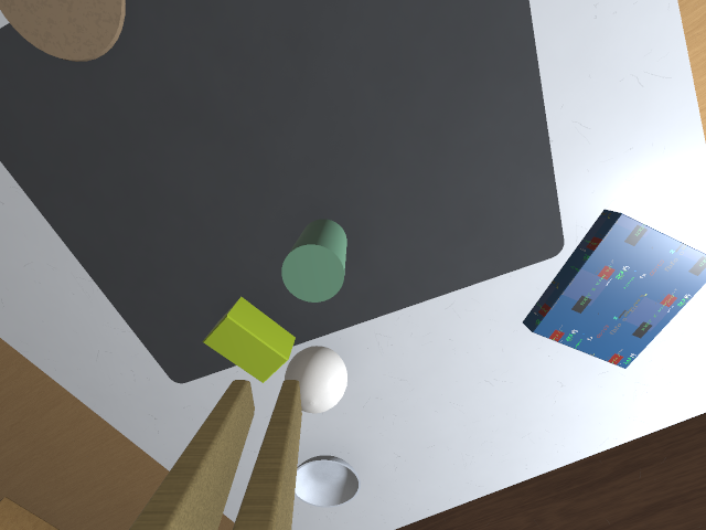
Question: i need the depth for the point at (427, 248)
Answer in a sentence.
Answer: I'd say 31 cm.

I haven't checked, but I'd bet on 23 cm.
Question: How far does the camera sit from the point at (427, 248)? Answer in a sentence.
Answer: The camera is 31 cm from the point at (427, 248).

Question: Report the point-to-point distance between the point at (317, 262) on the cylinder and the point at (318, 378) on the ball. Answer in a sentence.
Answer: They're about 13.9 cm apart.

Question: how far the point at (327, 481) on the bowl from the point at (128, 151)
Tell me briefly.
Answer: Close to 49.3 cm.

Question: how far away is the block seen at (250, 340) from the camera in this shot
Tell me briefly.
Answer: Around 30.2 cm.

